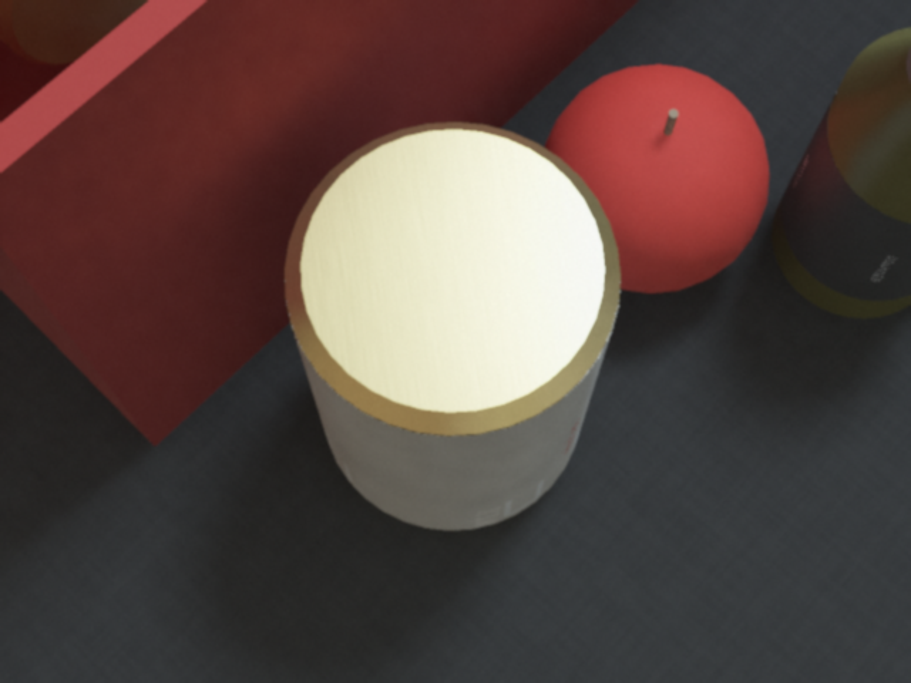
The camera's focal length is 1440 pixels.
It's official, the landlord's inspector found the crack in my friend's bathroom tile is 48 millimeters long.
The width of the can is 72 millimeters.
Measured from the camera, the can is 310 millimeters away.
